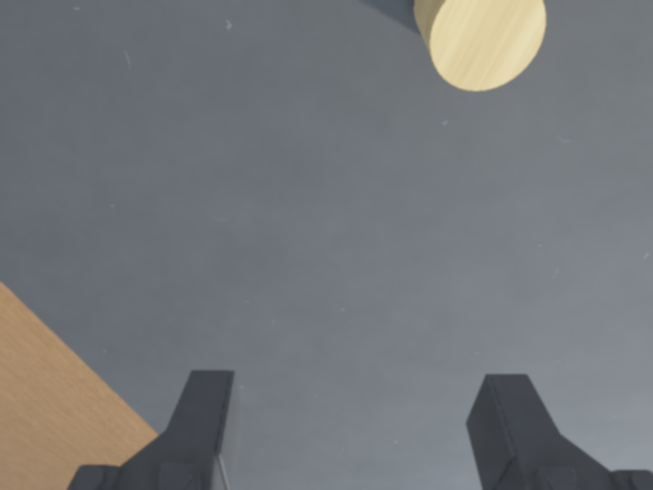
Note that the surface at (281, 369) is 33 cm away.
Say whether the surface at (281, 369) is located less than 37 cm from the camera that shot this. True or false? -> true
